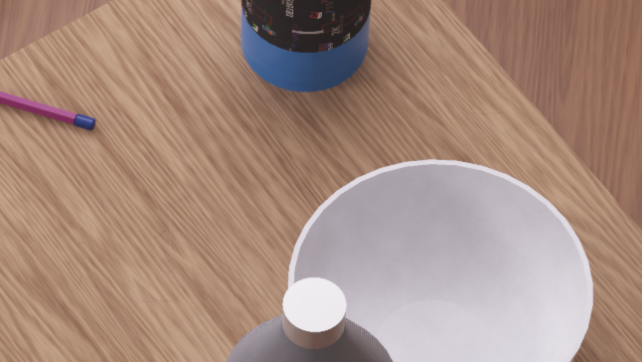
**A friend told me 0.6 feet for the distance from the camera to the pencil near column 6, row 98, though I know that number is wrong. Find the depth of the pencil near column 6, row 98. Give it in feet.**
Measured from the camera, the pencil near column 6, row 98 is 7.3 feet away.

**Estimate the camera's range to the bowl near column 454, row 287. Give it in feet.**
The bowl near column 454, row 287 sits 7.1 feet from the camera.

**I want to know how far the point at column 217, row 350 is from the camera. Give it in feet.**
The point at column 217, row 350 has a depth from the camera of 7.1 feet.

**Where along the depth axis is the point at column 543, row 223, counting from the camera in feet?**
The distance from the camera to the point at column 543, row 223 is 7 feet.

